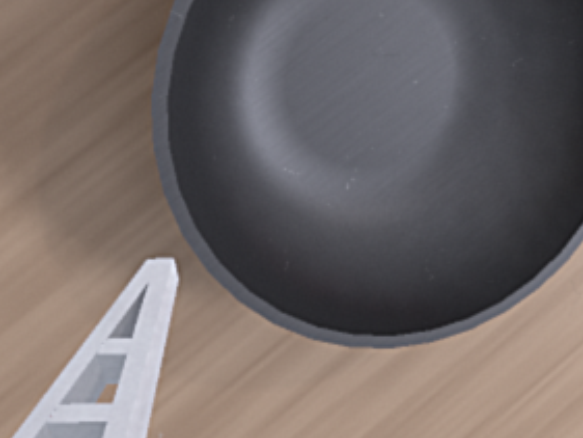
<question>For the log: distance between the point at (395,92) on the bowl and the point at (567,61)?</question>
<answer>0.043 m</answer>
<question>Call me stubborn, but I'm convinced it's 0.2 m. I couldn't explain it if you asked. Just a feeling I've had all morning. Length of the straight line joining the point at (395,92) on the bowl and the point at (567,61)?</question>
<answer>0.043 m</answer>
